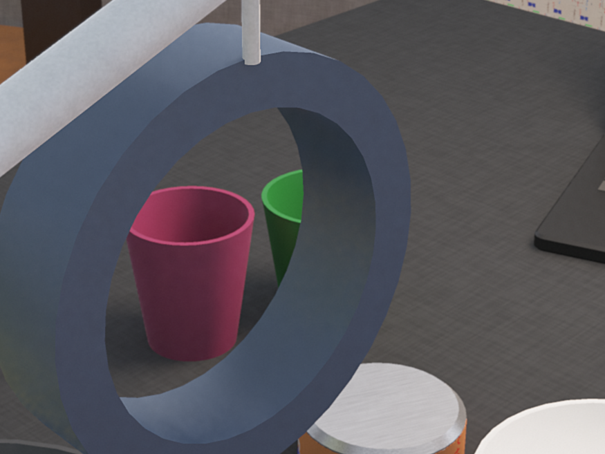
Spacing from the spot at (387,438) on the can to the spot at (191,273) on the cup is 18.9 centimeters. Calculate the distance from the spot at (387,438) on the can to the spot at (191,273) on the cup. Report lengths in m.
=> 0.189 meters
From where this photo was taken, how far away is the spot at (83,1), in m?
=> around 4.095 meters
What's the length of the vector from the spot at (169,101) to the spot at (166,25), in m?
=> around 0.024 meters
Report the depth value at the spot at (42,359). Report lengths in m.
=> around 0.329 meters
